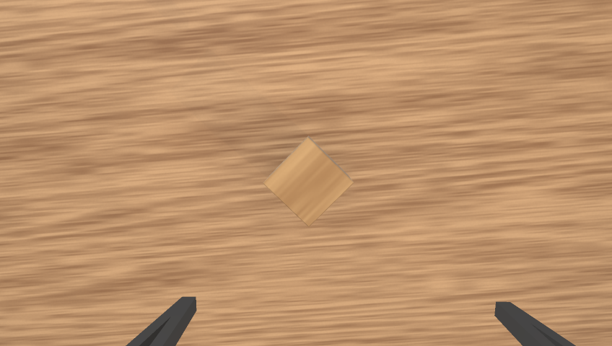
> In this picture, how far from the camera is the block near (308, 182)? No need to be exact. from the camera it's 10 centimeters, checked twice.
10 centimeters, as you mentioned.
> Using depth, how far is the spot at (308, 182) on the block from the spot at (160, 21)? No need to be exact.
7 centimeters
